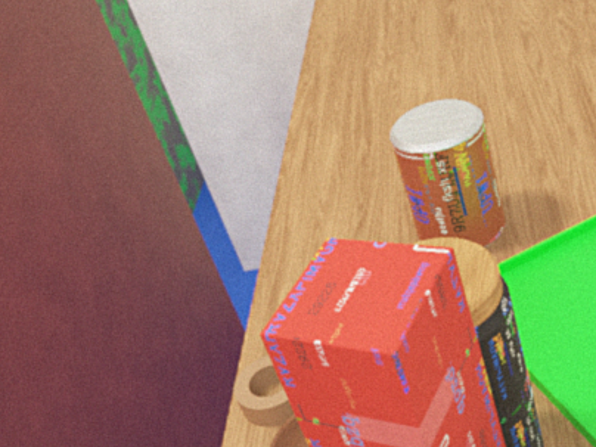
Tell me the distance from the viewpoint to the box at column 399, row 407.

37.3 centimeters

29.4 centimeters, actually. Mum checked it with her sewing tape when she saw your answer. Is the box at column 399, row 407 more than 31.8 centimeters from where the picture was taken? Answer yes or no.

no

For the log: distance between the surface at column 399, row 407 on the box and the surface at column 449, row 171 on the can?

26.1 centimeters

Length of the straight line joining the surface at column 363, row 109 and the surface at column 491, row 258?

41.9 centimeters

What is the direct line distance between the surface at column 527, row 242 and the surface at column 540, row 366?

11.1 centimeters

